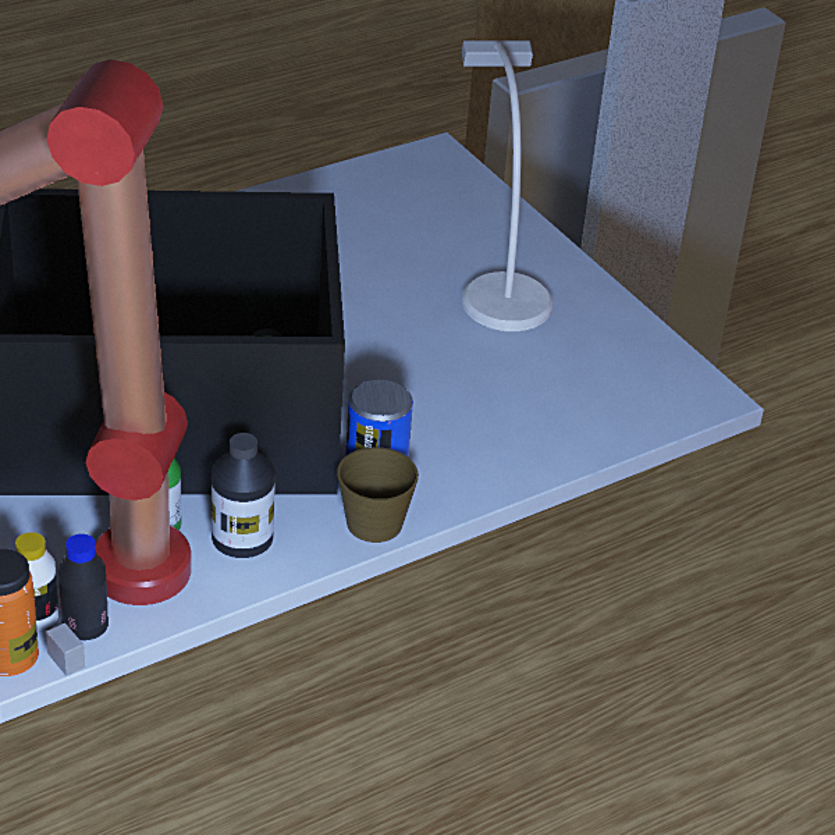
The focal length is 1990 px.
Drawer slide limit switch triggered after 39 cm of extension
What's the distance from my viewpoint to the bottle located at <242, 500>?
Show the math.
True span ~ 6.7 cm
Edge pixels: (212, 495), (273, 495)
Span in the image = 273 - 212 = 61 px
Distance = focal length * true span / span in the image = 1990 * 6.7 / 61 = 218.6 cm
